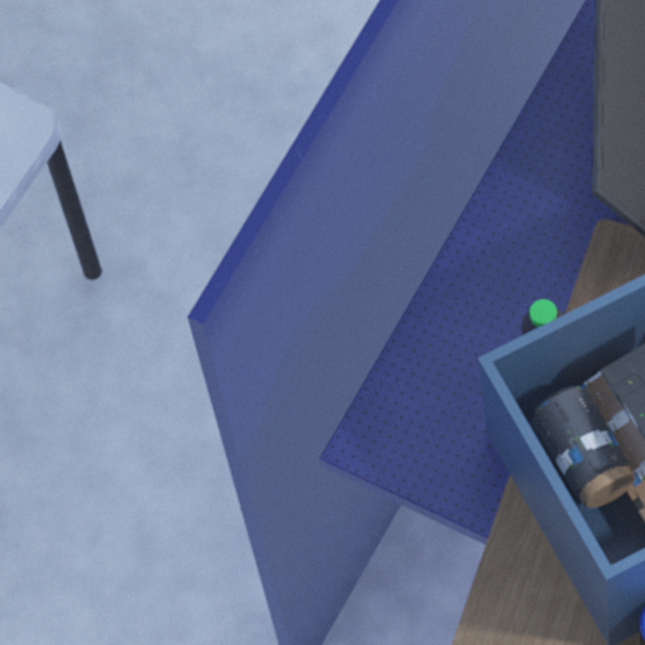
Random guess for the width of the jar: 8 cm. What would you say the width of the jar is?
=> 7 cm
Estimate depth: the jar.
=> 427 cm
